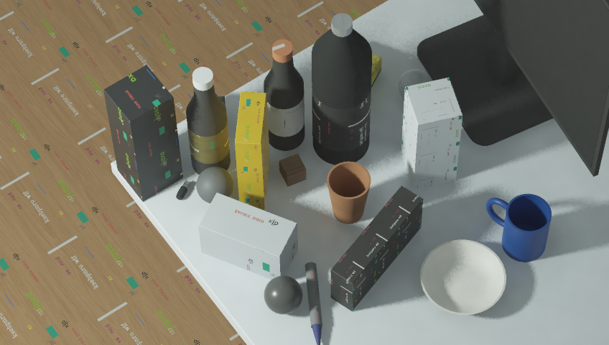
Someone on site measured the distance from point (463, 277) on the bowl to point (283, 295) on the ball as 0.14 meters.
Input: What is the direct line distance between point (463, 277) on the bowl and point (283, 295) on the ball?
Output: 0.14 meters
